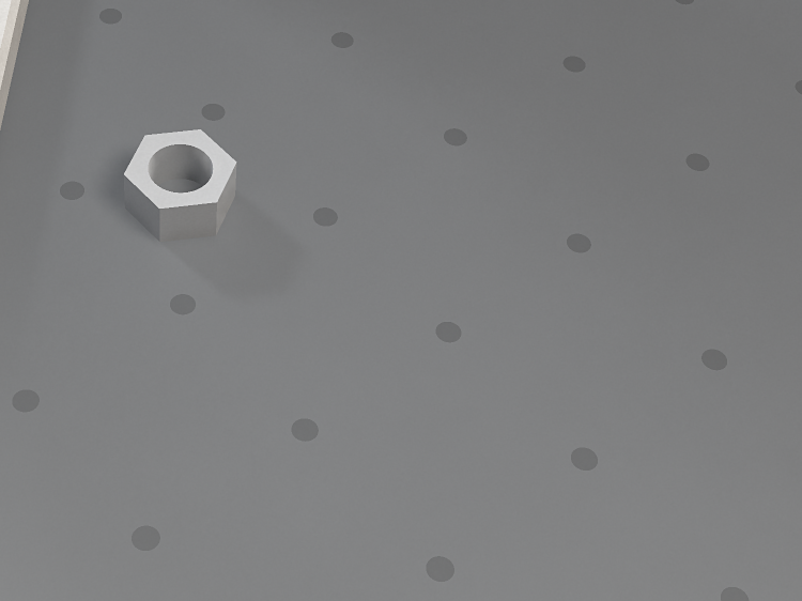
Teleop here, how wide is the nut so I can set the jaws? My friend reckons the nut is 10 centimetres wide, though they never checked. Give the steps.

Depth ≈ 41.8 cm
Opposite edges: (125, 191), (235, 180)
Span in pixels = √((235 - 125)² + (191 - 180)²) = 111 px
Focal length ≈ 1610 px
Actual span = depth · span in pixels / focal length = 41.8 · 111 / 1610 = 2.9 cm
